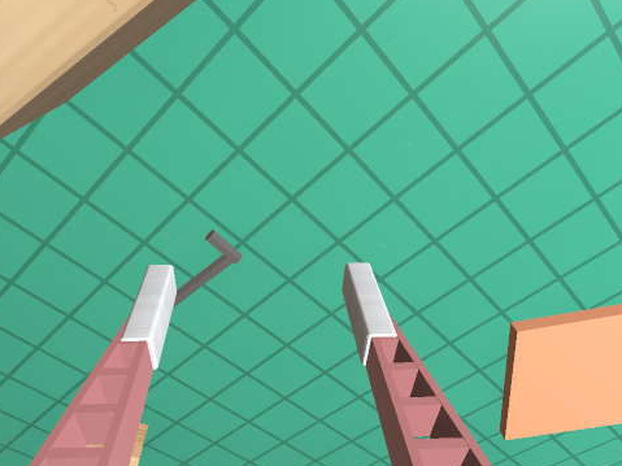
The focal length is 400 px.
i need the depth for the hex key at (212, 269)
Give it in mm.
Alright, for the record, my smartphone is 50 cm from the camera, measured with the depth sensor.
Estimated at 189 mm.
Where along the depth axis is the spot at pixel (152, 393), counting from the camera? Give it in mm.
241 mm.
